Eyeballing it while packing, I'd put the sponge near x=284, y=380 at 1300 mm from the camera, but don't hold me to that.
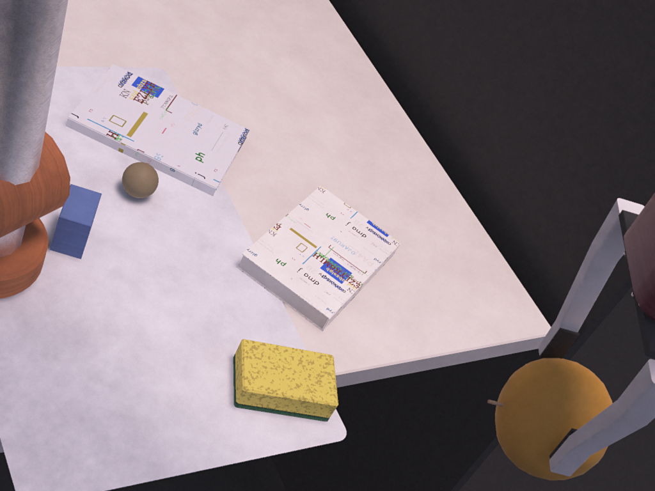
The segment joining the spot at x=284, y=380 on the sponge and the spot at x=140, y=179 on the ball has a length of 283 mm.
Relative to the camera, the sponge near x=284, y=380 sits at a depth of 1034 mm.
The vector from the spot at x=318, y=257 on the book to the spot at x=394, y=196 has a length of 203 mm.
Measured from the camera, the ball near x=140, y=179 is 1148 mm away.
